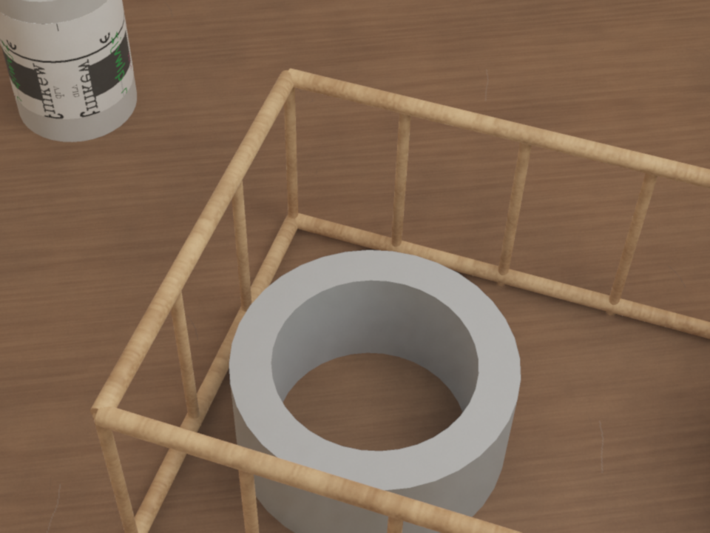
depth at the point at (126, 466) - 466 millimeters.
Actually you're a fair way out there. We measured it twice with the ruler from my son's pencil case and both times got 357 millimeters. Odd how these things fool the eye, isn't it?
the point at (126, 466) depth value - 357 millimeters.
